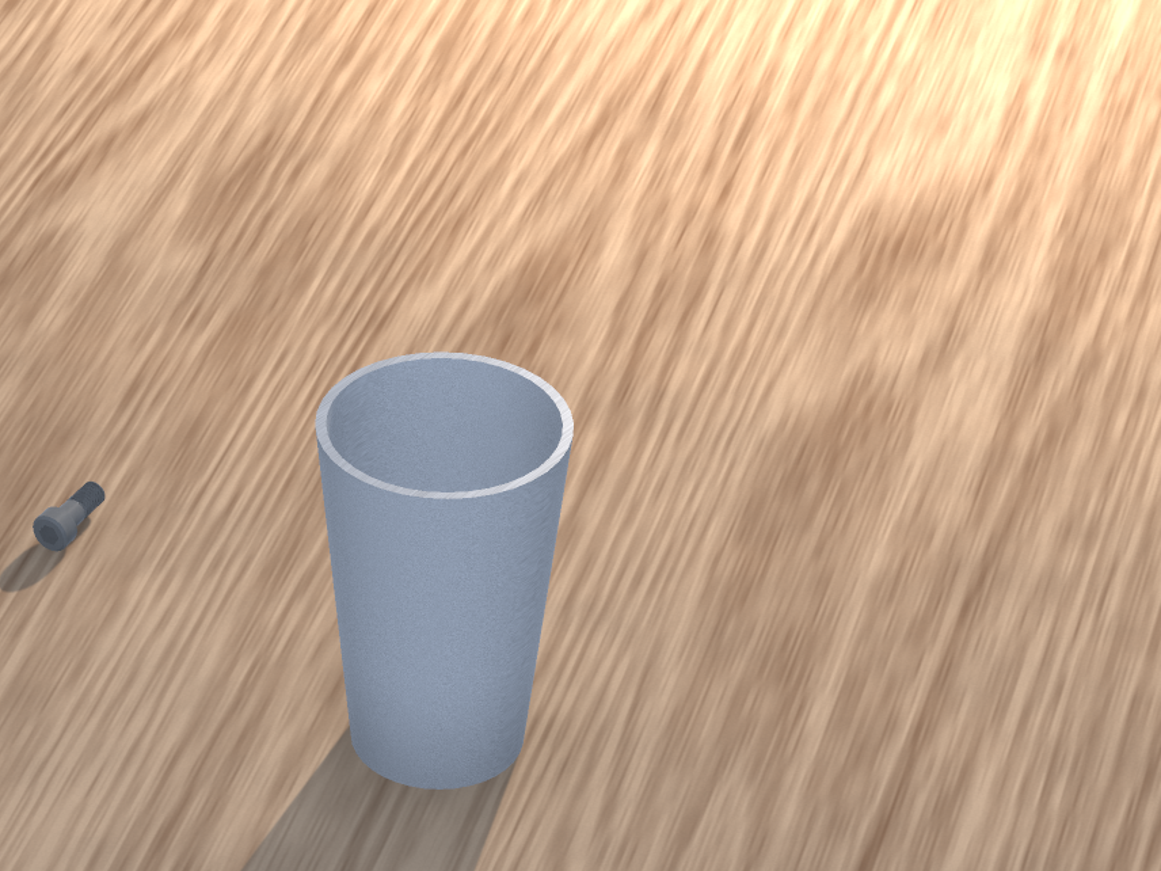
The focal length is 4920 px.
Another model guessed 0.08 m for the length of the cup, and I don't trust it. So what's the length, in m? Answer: 0.12 meters
